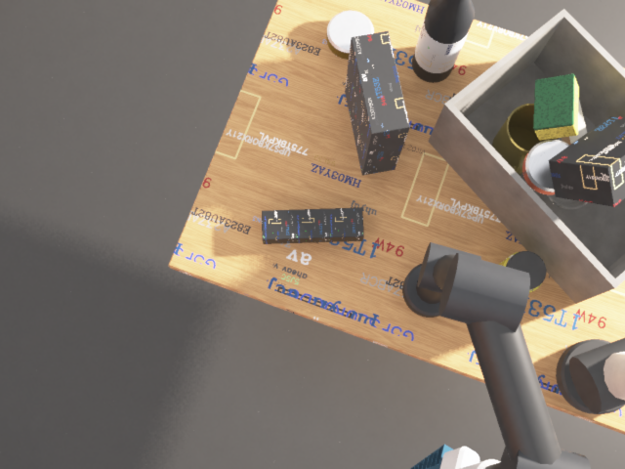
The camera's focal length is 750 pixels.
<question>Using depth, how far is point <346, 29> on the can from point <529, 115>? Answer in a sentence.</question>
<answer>The distance is about 36 centimetres.</answer>
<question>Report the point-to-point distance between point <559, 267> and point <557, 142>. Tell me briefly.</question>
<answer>~20.6 centimetres</answer>
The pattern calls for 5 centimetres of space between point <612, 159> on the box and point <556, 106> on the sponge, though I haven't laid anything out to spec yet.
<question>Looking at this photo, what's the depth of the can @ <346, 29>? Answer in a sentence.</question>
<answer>It's 136.7 centimetres away.</answer>
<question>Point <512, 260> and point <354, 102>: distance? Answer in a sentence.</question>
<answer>That's roughly 36.5 centimetres.</answer>
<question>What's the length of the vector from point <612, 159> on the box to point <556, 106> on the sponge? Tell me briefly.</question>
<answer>About 14.8 centimetres.</answer>
